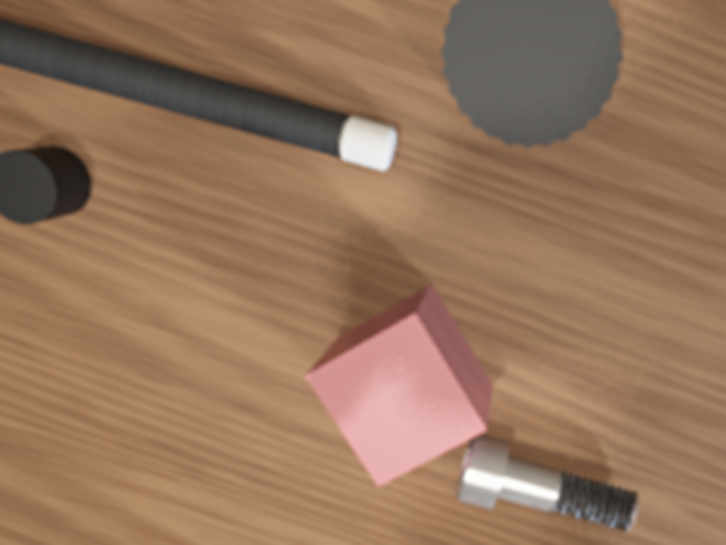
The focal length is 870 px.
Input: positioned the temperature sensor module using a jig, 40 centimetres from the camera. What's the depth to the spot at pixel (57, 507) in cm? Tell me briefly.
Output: 26.1 cm, roughly.
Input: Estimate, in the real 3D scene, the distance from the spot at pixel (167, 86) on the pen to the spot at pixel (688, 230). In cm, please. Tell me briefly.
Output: It's about 13 cm.
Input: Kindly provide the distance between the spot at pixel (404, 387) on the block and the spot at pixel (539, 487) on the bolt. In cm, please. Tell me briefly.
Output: Estimated: 4.9 cm.
